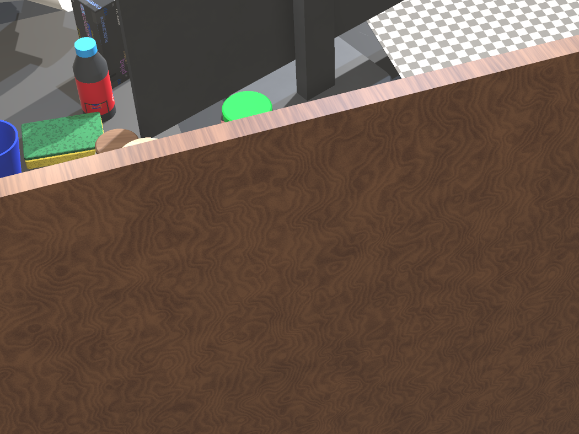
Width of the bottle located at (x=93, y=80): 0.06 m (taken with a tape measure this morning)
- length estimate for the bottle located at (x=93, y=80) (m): 0.14
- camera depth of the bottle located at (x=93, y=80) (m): 2.08
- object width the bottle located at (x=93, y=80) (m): 0.06
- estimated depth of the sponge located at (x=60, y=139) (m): 2.08
